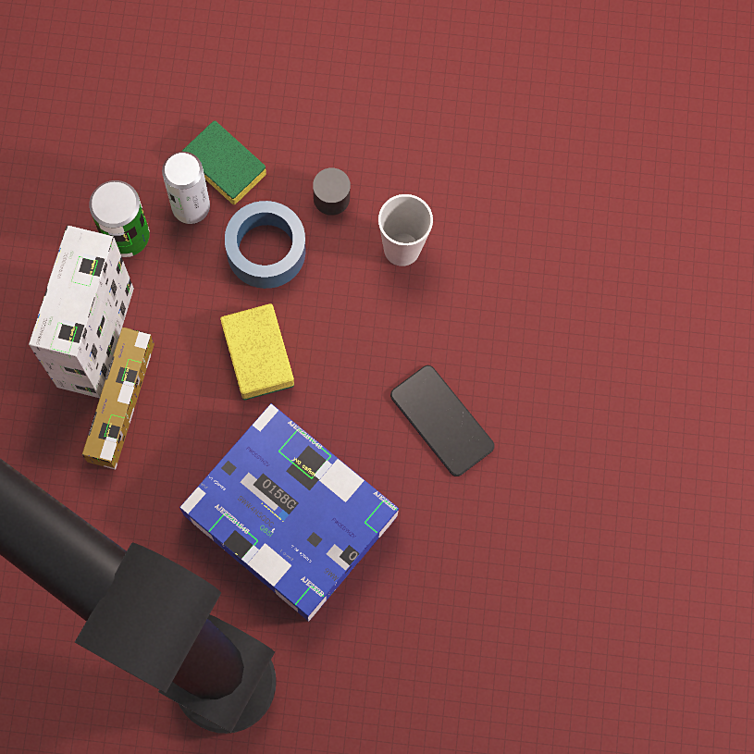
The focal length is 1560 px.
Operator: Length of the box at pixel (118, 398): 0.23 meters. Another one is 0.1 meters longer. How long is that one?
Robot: 0.33 meters
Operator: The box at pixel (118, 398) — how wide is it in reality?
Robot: 0.06 meters
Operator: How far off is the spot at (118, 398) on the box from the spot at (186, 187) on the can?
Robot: 0.36 meters
